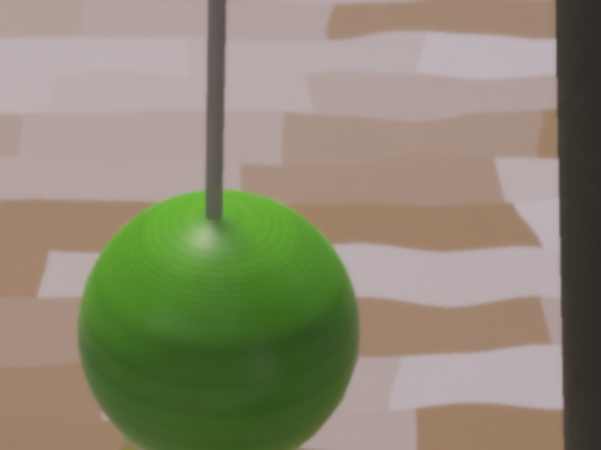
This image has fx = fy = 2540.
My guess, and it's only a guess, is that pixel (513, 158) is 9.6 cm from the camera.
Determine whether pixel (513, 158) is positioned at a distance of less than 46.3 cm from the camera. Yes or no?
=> No.
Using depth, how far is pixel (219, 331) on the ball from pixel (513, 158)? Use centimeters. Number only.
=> 27.5
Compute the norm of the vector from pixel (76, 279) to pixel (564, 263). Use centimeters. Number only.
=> 27.7
